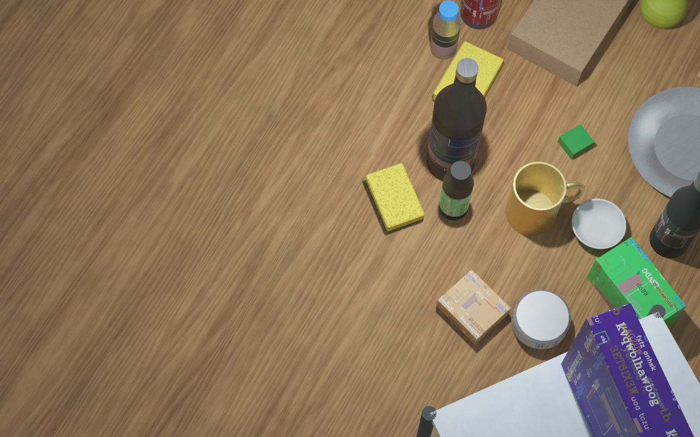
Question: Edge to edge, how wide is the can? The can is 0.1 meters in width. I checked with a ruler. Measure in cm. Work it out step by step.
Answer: Real size ≈ 10.0 cm, as given
There's nothing to calculate: the width is 10.0 cm.
